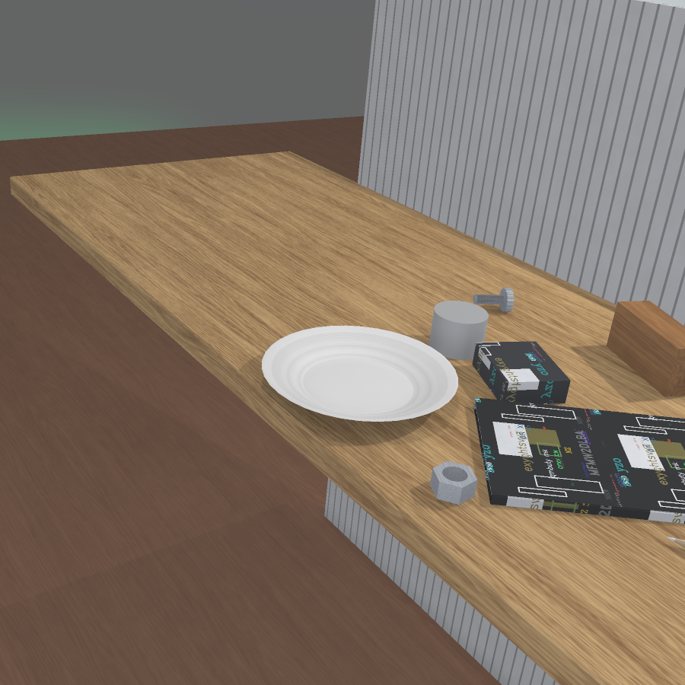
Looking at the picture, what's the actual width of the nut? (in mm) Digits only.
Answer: 35
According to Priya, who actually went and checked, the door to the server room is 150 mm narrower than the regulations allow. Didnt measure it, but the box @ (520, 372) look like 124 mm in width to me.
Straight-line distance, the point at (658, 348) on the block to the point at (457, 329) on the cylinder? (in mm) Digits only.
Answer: 206
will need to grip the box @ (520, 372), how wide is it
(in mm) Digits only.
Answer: 84
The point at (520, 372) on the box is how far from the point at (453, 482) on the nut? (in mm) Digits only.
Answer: 197
